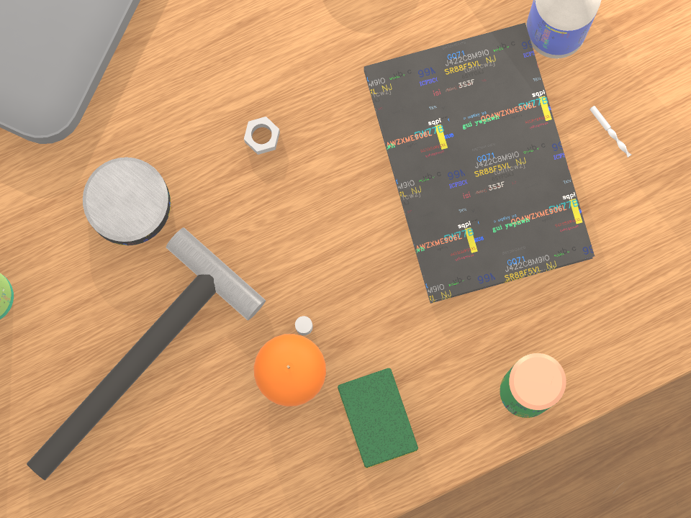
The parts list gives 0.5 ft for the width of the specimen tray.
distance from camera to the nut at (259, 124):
6.4 ft
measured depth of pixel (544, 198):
6.4 ft
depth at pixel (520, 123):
6.4 ft
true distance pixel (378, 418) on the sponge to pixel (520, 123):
1.1 ft
